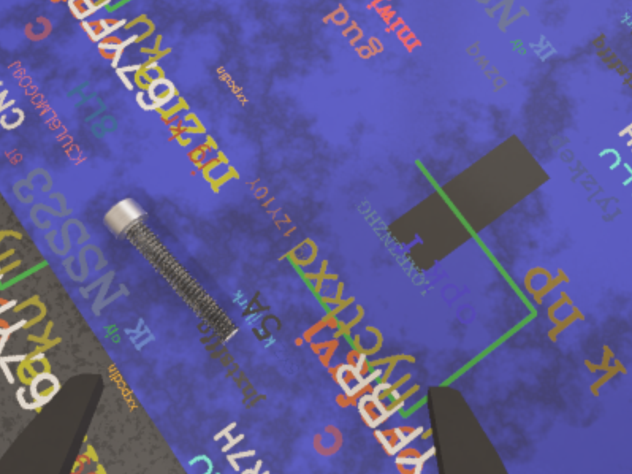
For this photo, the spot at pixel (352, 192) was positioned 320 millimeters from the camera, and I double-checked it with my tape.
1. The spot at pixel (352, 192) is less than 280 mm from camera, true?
no
